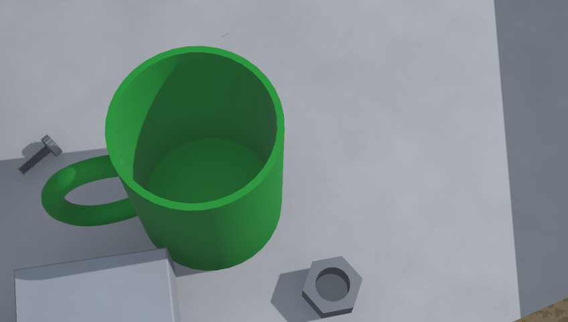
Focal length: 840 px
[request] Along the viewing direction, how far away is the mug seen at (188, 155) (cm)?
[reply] 43.5
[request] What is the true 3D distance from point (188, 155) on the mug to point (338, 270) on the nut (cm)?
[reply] 9.8
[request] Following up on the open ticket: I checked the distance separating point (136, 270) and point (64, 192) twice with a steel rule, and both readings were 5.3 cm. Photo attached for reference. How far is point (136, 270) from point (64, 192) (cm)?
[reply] 5.3
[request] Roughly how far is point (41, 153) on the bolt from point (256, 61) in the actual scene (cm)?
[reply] 12.5
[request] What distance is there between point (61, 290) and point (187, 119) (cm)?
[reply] 10.2
